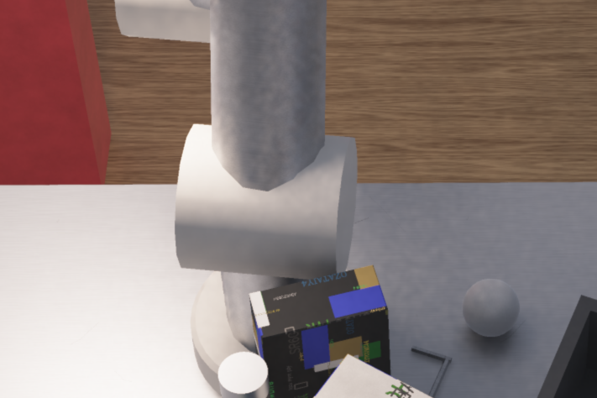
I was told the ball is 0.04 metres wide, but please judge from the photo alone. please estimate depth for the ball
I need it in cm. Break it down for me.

True span ≈ 4.1 cm
Endpoints: (463, 307), (519, 307)
Span in pixels = 519 - 463 = 56 px
Focal length ≈ 2140 px
Distance = focal length · true span / span in pixels = 2140 · 4.1 / 56 = 156.7 cm
